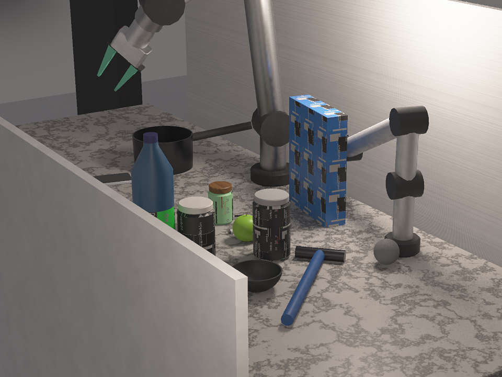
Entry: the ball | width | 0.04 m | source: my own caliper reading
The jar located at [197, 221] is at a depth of 1.59 m.
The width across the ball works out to 0.04 m.
